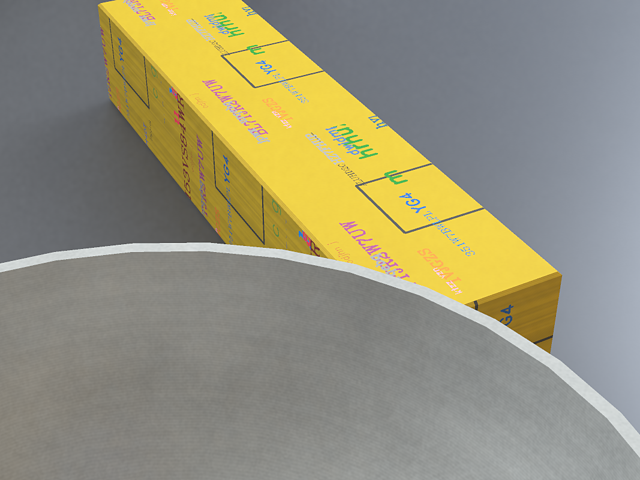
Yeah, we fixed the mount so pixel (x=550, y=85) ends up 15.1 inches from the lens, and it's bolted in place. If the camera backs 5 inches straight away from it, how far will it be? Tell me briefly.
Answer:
Going by the figure you gave, it's 20.1 inches.
